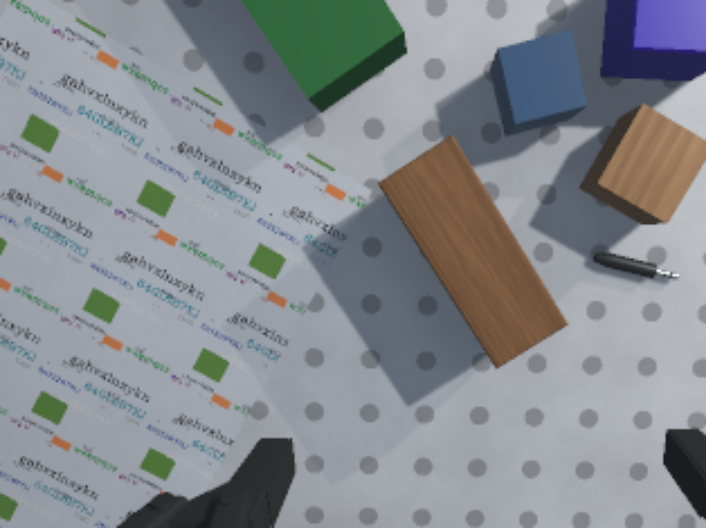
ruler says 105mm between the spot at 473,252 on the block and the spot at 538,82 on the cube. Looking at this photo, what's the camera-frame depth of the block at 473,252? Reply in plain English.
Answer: Along the camera's viewing axis, the block at 473,252 is 306mm out.
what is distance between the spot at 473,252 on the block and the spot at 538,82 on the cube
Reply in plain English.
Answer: The direct distance between the spot at 473,252 on the block and the spot at 538,82 on the cube works out to 105mm.
